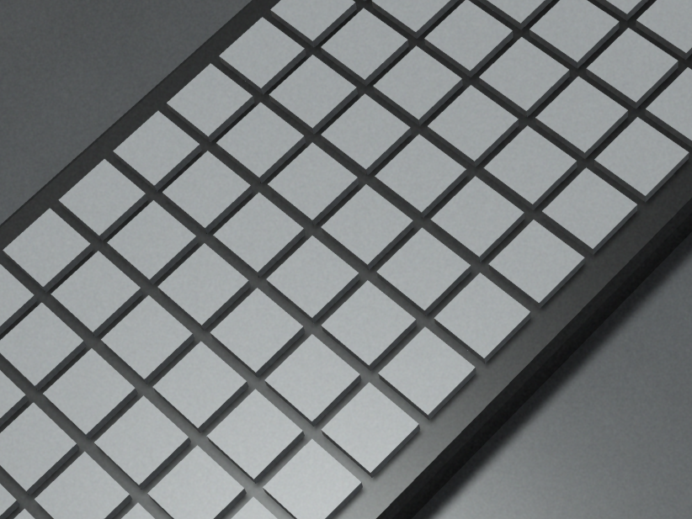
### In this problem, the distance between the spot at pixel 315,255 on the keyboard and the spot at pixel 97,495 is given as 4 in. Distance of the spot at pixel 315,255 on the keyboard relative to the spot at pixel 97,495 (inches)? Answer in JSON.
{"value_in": 4}

